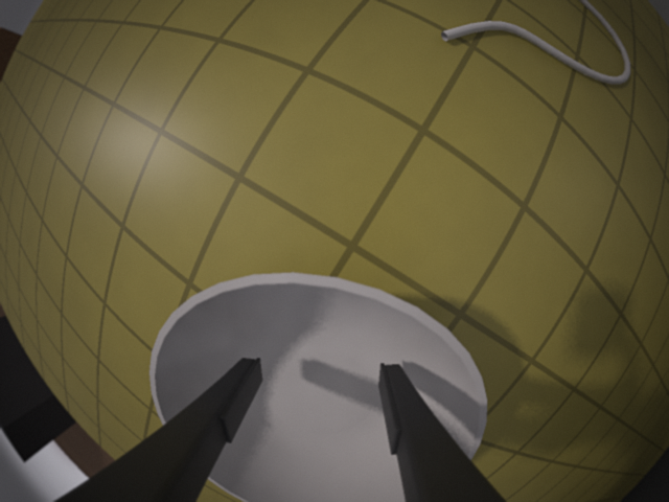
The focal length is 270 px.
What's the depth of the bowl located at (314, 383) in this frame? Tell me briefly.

Its depth is about 0.12 metres.

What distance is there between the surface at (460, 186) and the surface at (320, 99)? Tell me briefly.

The distance is about 0.073 metres.

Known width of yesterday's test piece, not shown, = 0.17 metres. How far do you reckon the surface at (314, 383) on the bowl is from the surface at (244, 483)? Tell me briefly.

I get 0.076 metres.

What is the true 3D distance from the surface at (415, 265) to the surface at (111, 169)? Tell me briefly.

Approximately 0.182 metres.

